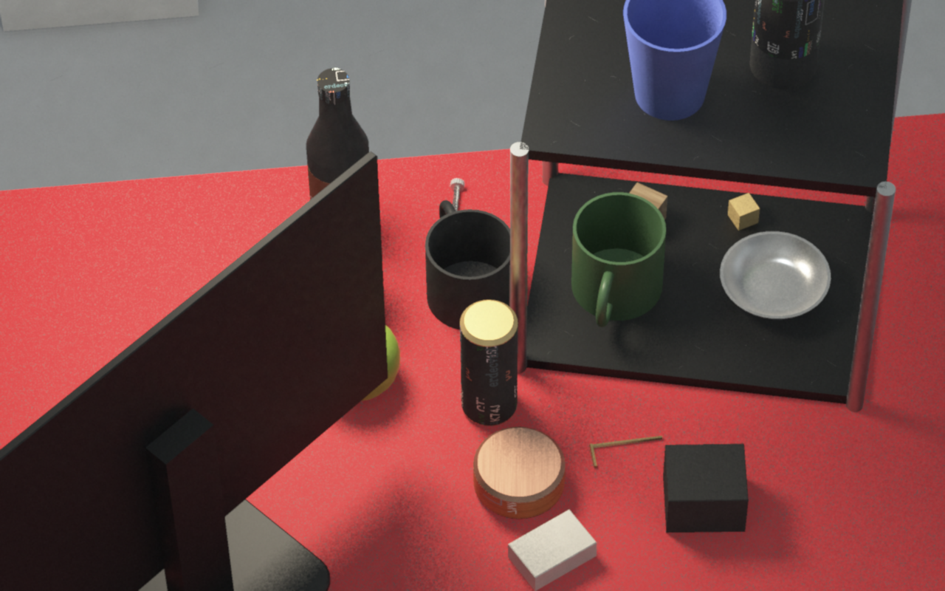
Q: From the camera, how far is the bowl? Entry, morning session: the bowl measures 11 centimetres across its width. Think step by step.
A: Real span = 11.0 cm (from the question)
Opposite edges: (720, 275), (830, 275)
Span in pixels = 830 - 720 = 110 px
Focal length ≈ 3250 px
Depth = focal length · real span / span in pixels = 3250 · 11.0 / 110 = 325.0 cm
